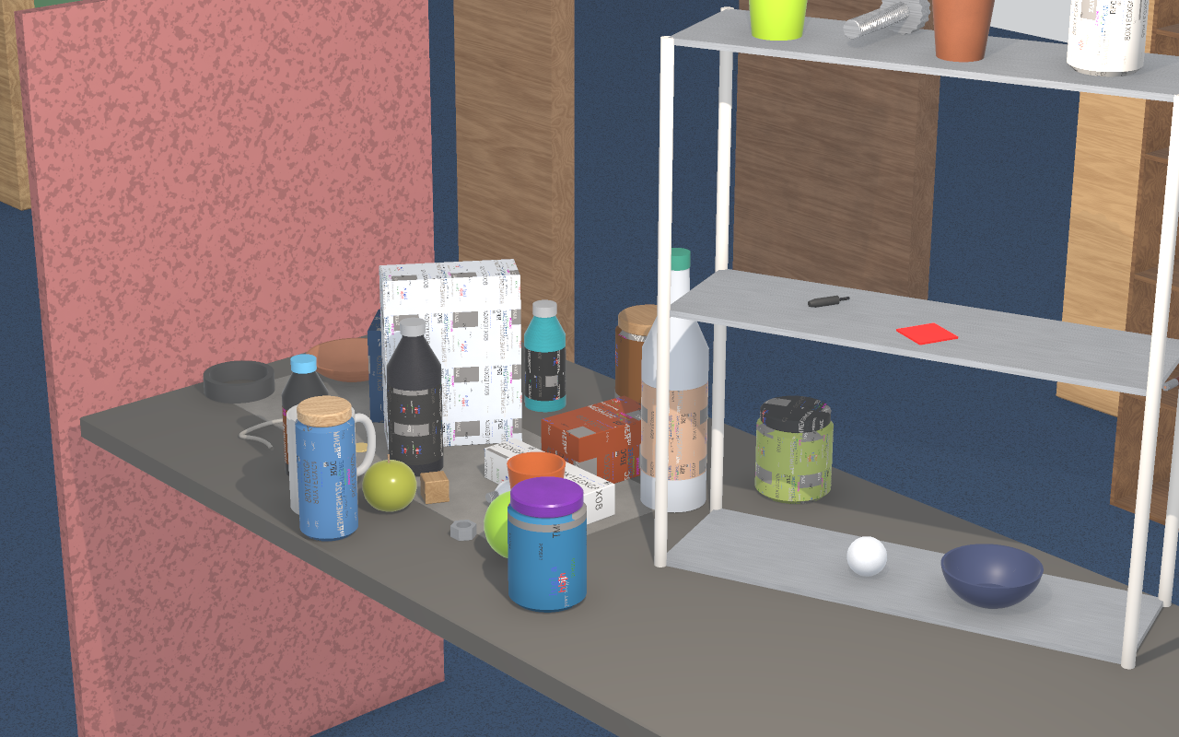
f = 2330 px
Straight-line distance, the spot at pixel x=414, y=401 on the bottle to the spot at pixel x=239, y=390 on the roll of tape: 0.3 metres.
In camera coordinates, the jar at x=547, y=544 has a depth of 2.4 metres.
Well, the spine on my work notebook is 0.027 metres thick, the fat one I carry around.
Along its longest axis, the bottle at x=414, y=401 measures 0.2 metres.
